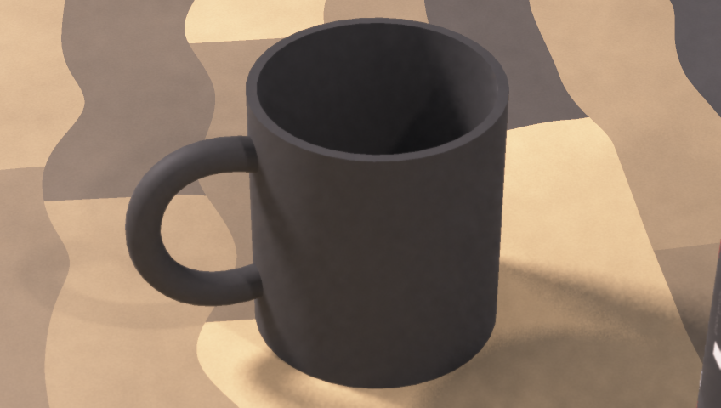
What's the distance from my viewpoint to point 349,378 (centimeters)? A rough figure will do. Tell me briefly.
54 cm, roughly.
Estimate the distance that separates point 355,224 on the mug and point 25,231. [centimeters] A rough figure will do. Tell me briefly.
I get 14 cm.
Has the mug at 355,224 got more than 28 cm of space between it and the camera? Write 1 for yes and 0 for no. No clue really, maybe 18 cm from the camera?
1.
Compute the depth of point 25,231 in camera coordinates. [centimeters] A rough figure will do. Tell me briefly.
The camera is 60 cm from point 25,231.
